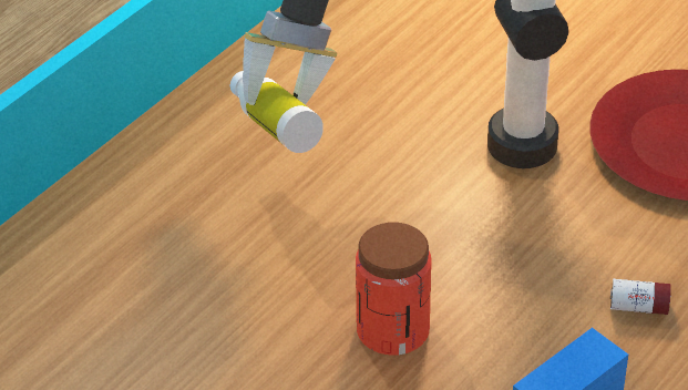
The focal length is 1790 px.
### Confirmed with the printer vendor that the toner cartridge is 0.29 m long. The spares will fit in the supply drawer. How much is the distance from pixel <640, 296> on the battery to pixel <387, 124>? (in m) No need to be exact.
I get 0.4 m.

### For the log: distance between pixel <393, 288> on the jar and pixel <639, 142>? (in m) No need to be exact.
That's roughly 0.5 m.

